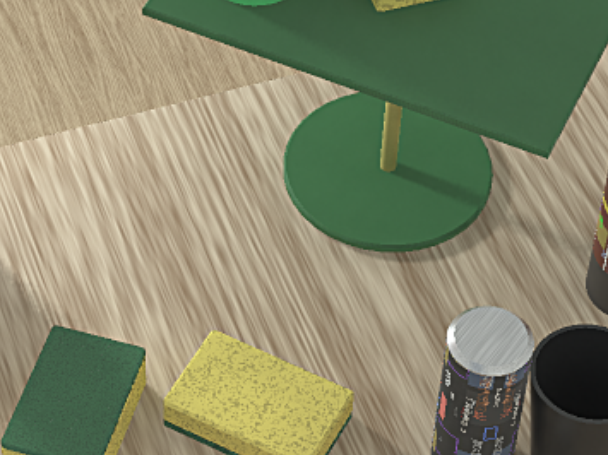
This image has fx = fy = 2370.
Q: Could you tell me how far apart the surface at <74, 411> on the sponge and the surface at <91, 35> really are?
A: 1.23 m
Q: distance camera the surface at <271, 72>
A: 2.66 m
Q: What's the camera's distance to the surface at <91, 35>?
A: 2.69 m
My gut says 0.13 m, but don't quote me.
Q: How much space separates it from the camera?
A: 2.69 m
